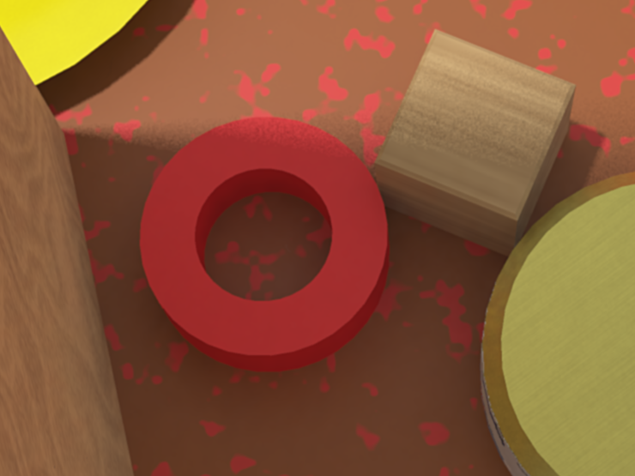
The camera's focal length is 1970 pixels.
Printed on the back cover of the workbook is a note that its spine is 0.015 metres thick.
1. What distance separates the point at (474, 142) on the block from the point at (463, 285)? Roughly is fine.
Approx. 0.04 metres.
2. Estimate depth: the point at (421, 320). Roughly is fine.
Approx. 0.47 metres.
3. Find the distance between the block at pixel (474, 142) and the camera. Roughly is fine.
Approx. 0.44 metres.
